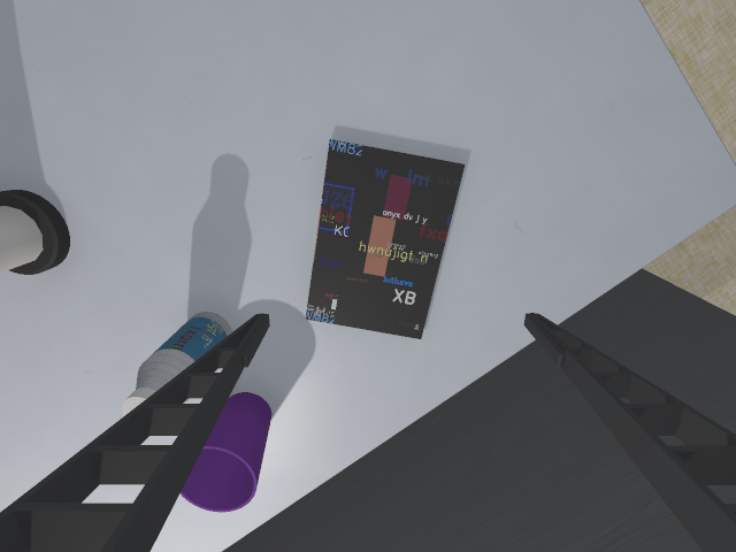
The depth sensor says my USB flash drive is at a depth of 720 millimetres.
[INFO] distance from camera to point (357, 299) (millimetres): 432
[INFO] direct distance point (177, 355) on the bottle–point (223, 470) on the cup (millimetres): 173
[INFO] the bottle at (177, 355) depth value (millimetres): 369
